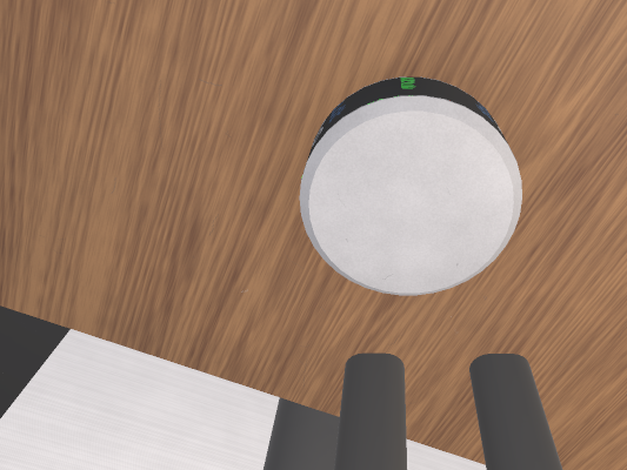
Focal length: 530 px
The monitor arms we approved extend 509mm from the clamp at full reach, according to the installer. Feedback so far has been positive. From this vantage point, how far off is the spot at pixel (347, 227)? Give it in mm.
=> 204
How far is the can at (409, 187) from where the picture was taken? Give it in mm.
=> 193
